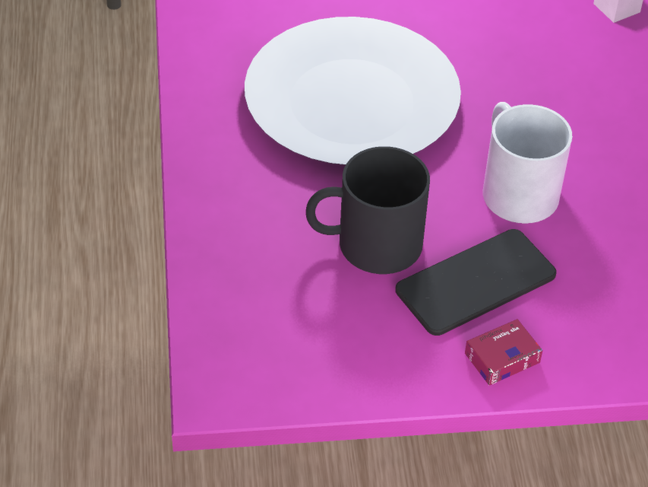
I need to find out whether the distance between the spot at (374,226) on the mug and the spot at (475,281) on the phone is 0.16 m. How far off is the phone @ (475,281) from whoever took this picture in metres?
1.57 m
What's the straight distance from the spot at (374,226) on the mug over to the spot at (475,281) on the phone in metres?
0.13 m
